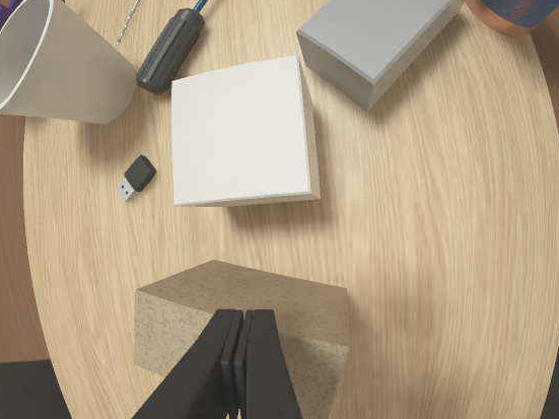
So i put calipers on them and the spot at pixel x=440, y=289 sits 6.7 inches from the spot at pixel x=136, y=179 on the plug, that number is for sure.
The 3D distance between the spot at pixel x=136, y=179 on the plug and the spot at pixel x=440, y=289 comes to 6.7 inches.
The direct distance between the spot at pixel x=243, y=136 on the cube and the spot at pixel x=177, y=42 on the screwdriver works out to 3.6 inches.
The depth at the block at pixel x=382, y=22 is 4 inches.
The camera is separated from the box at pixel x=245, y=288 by 4.5 inches.
